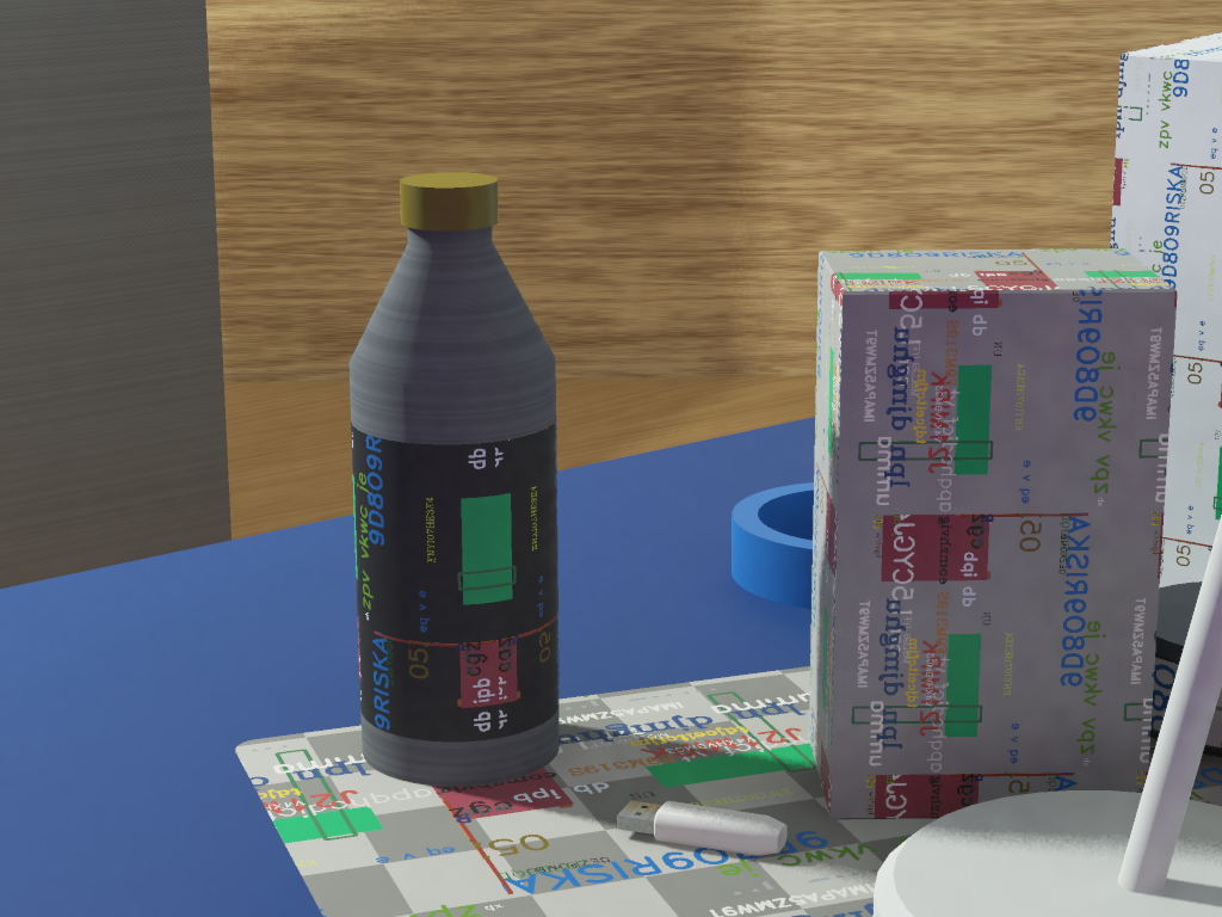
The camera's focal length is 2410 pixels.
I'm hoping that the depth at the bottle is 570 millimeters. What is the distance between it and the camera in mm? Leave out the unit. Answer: 732
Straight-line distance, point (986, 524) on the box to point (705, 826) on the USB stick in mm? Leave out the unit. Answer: 121
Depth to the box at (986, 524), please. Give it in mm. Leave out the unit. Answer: 707
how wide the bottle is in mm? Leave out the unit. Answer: 63
